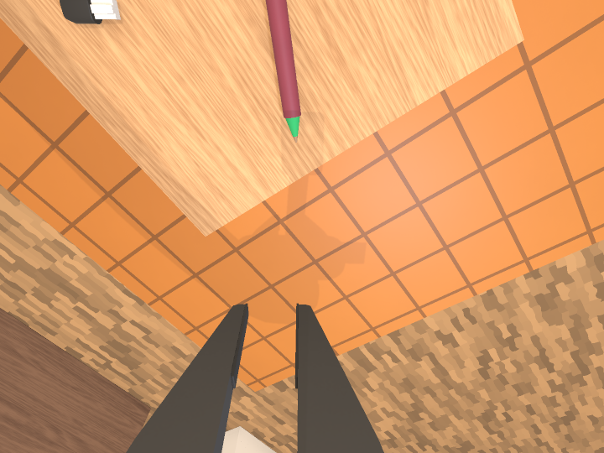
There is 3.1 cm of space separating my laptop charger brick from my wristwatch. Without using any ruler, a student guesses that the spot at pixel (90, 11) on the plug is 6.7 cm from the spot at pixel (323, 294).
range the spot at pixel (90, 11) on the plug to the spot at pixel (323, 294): 31 cm
